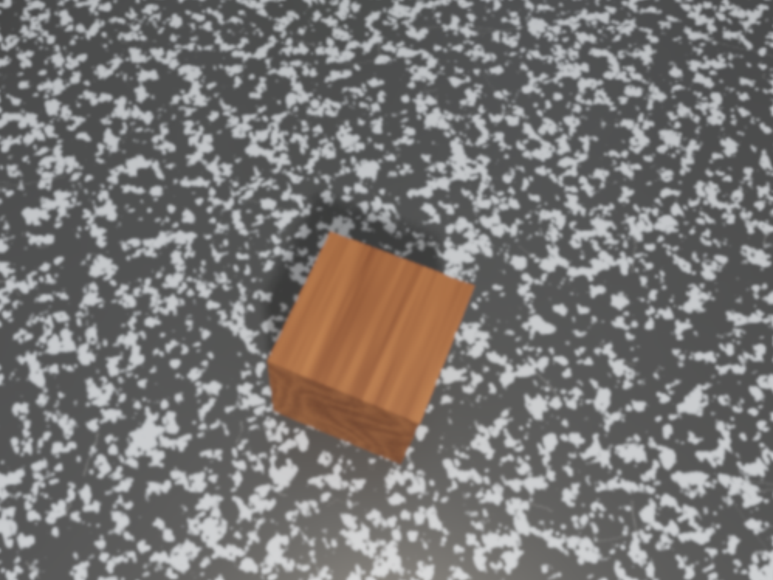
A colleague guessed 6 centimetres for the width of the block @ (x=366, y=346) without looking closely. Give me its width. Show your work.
Distance from the camera ≈ 22.3 cm
Endpoints: (290, 313), (438, 375)
Size in the image = √((438 − 290)² + (375 − 313)²) = 160 px
Focal length ≈ 790 px
True size = distance from the camera × size in the image ÷ focal length = 22.3 × 160 ÷ 790 = 4.5 cm
